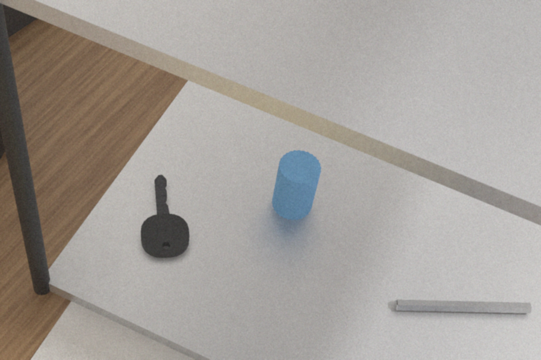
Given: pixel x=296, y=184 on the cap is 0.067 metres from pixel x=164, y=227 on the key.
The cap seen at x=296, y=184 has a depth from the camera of 0.411 metres.
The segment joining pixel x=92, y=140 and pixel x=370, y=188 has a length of 0.149 metres.
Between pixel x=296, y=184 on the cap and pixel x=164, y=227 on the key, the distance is 0.067 metres.
